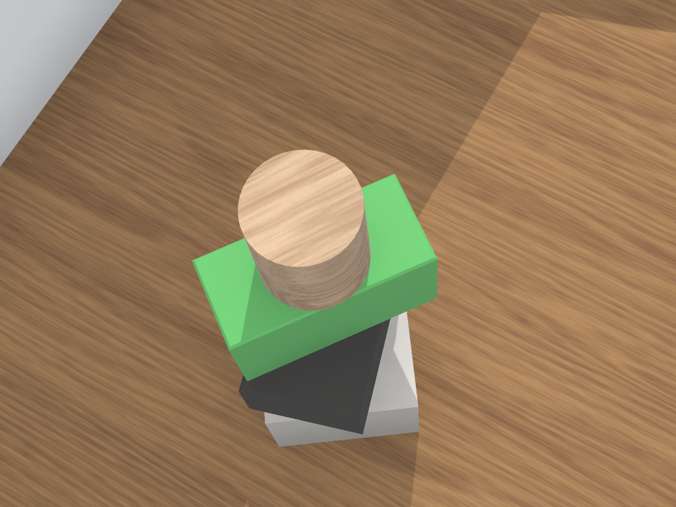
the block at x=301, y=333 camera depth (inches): 12.6
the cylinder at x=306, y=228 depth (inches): 11.1
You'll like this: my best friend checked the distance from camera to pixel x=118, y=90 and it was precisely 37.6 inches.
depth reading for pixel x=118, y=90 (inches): 37.6
